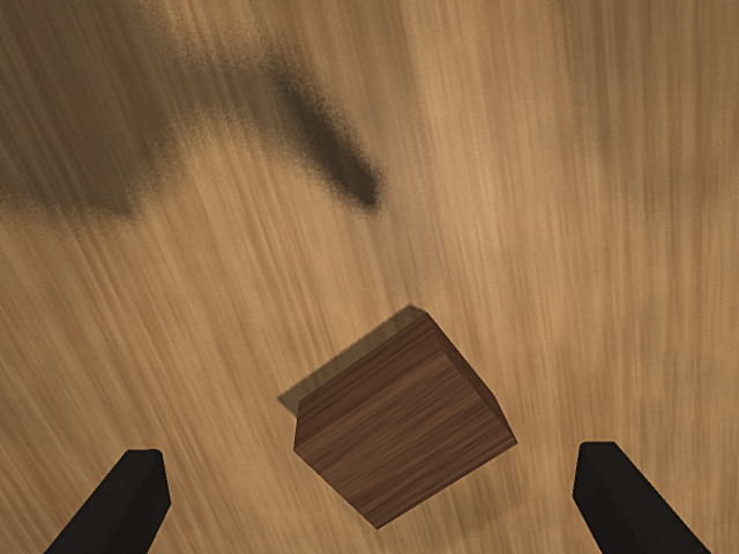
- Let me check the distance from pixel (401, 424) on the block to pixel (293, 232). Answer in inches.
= 3.7
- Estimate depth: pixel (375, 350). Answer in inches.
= 9.4
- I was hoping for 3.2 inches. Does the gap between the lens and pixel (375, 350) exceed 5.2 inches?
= yep
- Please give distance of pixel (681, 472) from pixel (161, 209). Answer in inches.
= 11.8
